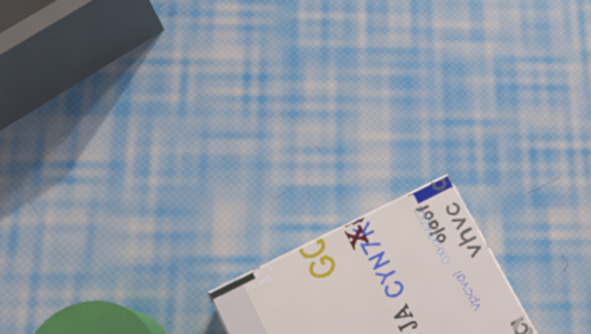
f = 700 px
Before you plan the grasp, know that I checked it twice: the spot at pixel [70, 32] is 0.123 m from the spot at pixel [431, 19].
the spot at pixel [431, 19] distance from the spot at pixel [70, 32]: 0.123 m
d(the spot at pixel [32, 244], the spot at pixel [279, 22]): 0.114 m
